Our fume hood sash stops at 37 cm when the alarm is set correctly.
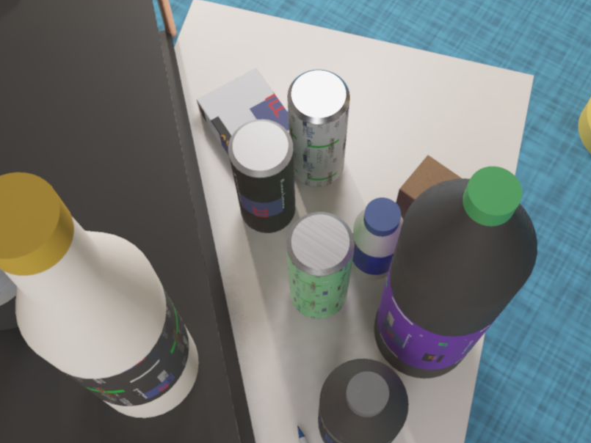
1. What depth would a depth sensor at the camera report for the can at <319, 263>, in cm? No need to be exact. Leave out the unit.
62
